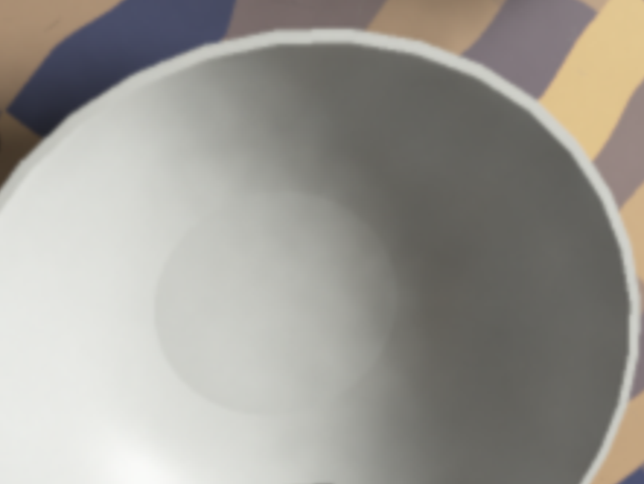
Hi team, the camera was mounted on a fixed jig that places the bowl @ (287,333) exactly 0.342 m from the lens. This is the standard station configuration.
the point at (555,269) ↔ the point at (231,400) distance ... 0.127 m
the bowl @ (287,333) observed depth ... 0.342 m
